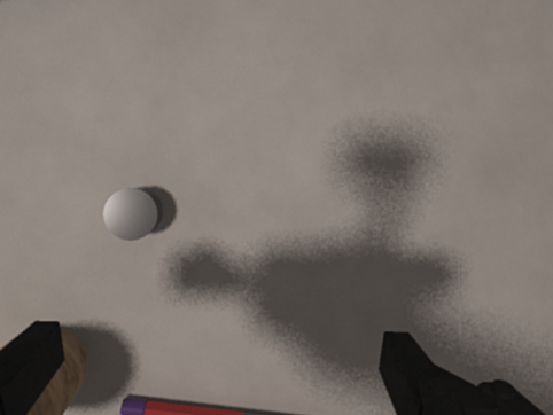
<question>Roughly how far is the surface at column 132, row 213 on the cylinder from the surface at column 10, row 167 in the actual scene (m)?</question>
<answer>0.081</answer>
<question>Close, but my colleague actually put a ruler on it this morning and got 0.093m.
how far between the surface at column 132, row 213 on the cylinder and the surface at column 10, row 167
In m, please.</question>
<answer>0.093</answer>
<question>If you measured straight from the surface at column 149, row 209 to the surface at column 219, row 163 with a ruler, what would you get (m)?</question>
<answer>0.06</answer>
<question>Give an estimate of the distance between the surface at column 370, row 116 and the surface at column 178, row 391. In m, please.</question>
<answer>0.24</answer>
